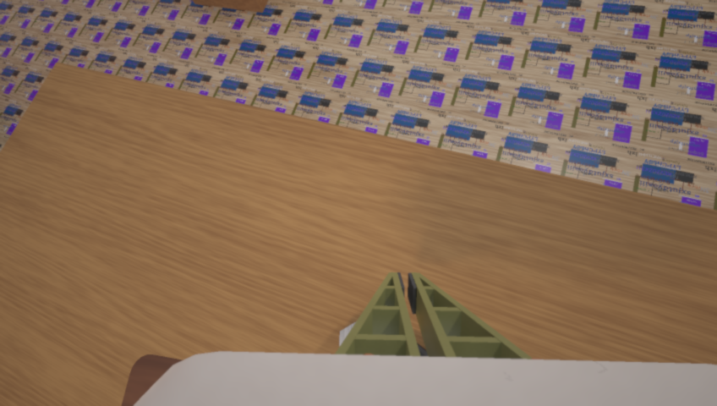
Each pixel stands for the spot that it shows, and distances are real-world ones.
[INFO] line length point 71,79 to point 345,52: 1028 mm.
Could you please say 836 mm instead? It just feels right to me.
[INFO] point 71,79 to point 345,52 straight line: 1028 mm.
